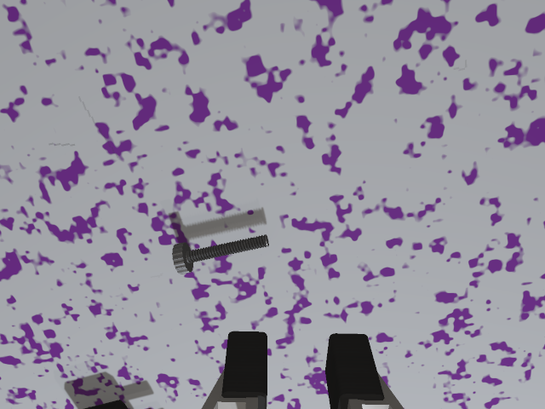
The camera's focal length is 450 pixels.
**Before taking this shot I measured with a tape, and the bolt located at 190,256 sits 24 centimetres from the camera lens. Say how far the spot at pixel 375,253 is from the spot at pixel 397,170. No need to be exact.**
5 centimetres.

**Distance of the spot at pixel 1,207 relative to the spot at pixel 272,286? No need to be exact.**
15 centimetres.

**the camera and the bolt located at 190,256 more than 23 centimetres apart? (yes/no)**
Yes.

